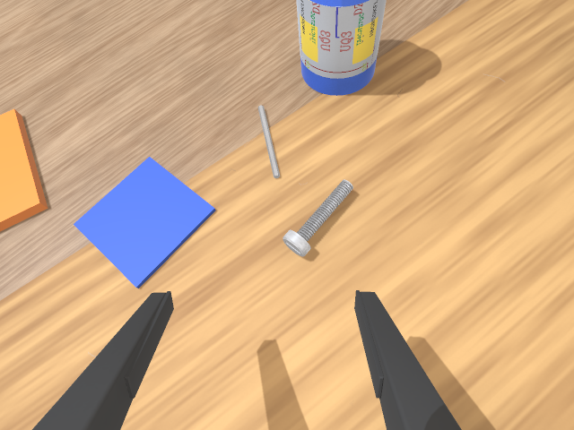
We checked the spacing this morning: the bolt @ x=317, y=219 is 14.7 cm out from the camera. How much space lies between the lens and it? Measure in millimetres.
147
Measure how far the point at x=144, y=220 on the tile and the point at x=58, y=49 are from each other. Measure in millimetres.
141
